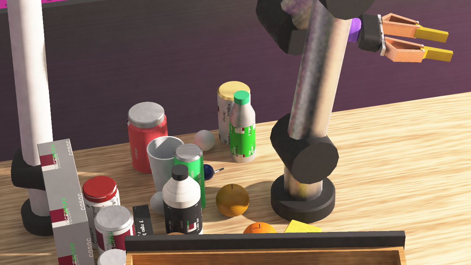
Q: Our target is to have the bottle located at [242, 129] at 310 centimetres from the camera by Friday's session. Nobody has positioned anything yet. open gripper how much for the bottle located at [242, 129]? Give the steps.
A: Distance from the camera ≈ 198.3 cm
Edges: (229, 127), (255, 126)
Apparent span = √((255 − 229)² + (127 − 126)²) = 26 px
Focal length ≈ 1010 px
Actual span = distance from the camera × apparent span ÷ focal length = 198.3 × 26 ÷ 1010 = 5.1 cm
